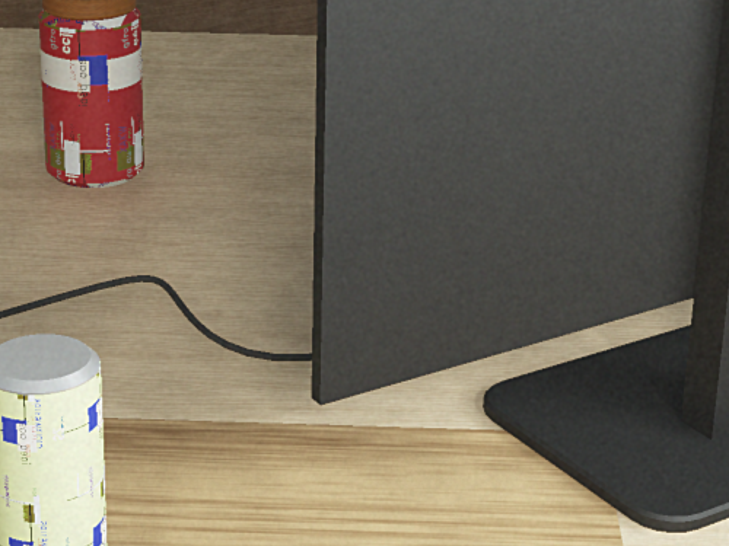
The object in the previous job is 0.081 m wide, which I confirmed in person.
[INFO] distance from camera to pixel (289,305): 1.18 m
